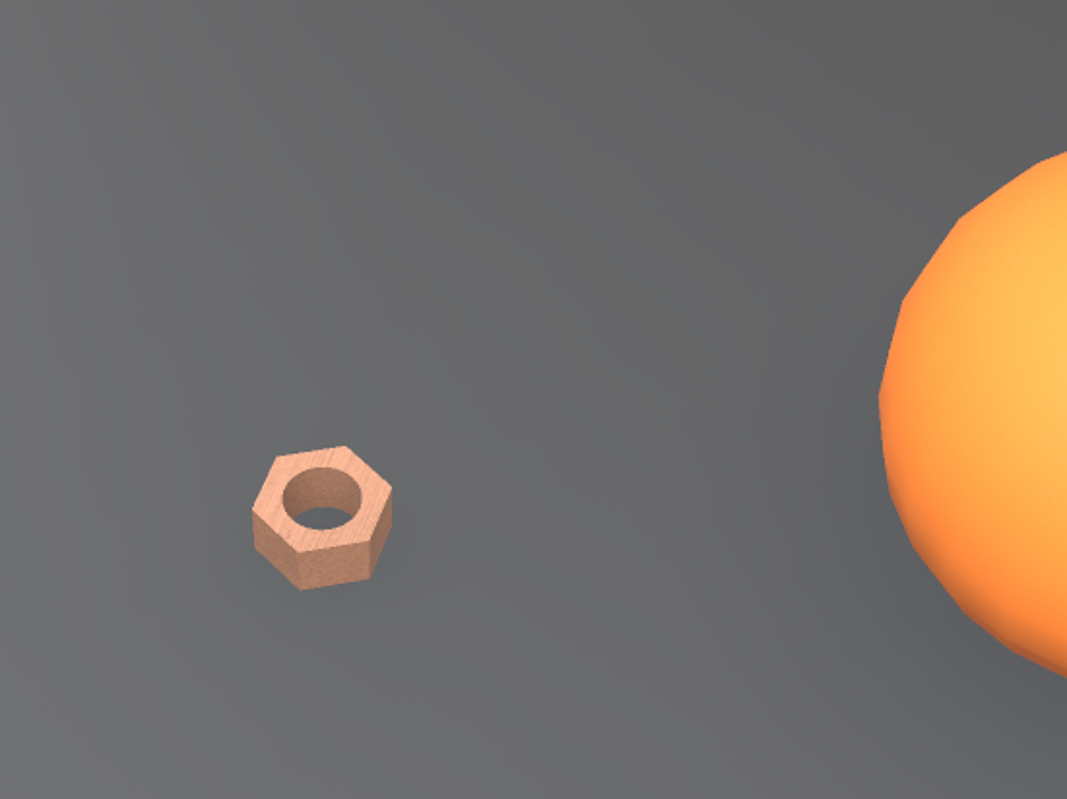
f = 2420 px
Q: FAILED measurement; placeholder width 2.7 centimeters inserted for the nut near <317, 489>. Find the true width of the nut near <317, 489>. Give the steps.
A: Distance from the camera ≈ 37.5 cm
Edge pixels: (255, 528), (390, 507)
Apparent span = √((390 − 255)² + (528 − 507)²) = 137 px
Actual span = distance from the camera × apparent span ÷ focal length = 37.5 × 137 ÷ 2420 = 2.1 cm
